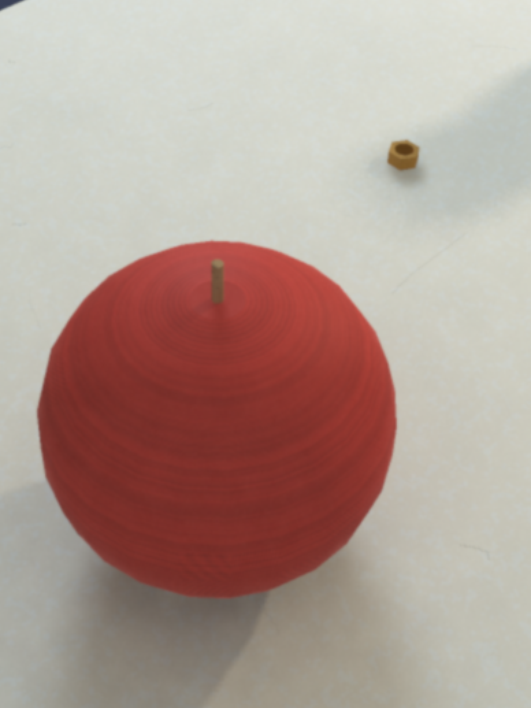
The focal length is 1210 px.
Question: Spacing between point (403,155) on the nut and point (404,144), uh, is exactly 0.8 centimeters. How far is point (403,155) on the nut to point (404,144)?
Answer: 0.8 centimeters.

